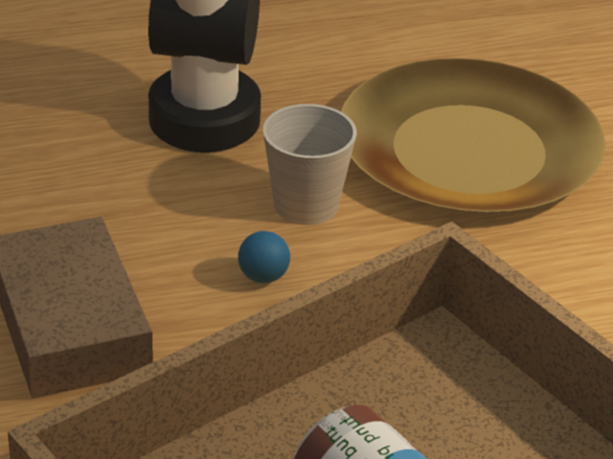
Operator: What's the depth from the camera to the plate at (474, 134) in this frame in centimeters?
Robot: 158 centimeters.
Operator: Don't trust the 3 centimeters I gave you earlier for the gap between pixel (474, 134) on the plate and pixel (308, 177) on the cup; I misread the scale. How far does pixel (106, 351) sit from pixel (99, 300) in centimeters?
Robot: About 5 centimeters apart.
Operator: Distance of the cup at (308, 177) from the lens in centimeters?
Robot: The camera is 143 centimeters from the cup at (308, 177).
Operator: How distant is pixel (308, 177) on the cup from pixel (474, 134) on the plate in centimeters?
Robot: My estimate is 22 centimeters.
